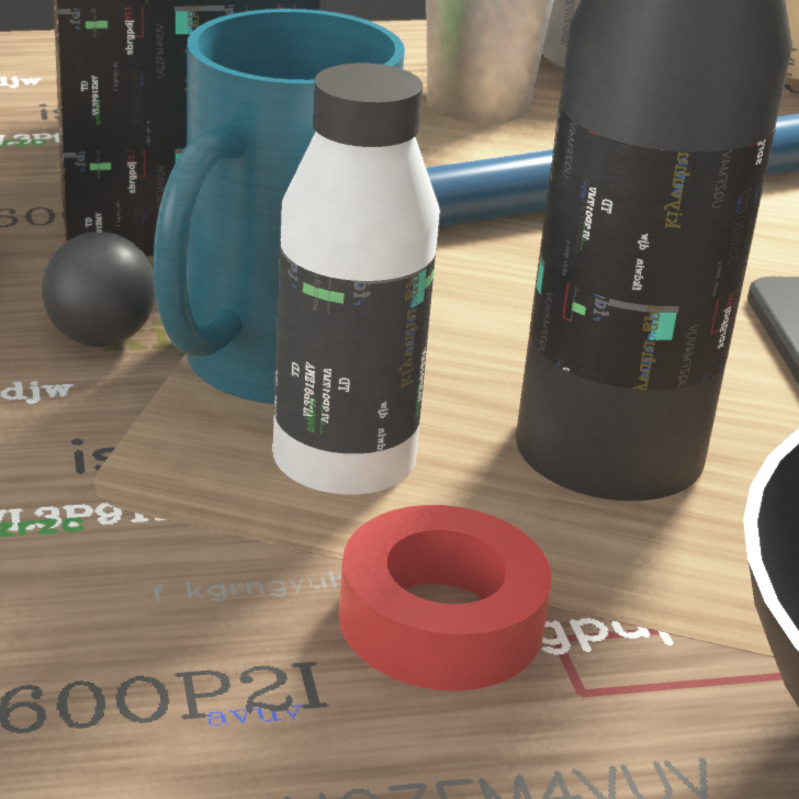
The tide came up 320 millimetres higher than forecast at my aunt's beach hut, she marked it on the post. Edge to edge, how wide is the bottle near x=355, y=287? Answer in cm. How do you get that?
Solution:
Depth ≈ 46.0 cm
Opposite edges: (278, 273), (433, 283)
Size in pixels = √((433 − 278)² + (283 − 273)²) = 155 px
Focal length ≈ 1590 px
Real size = depth × size in pixels ÷ focal length = 46.0 × 155 ÷ 1590 = 4.5 cm
